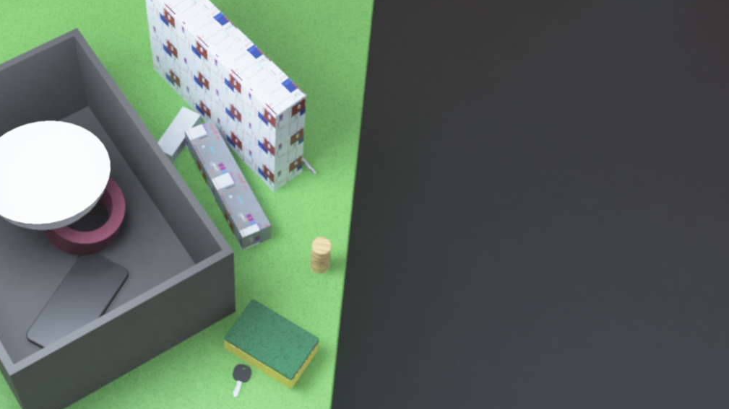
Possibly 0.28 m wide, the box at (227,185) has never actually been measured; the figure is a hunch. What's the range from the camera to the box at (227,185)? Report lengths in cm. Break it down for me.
True size ≈ 4.9 cm
Edges: (212, 193), (243, 176)
Apparent size = √((243 - 212)² + (193 - 176)²) = 35 px
Focal length ≈ 1290 px
Depth = focal length · true size / apparent size = 1290 · 4.9 / 35 = 180.6 cm
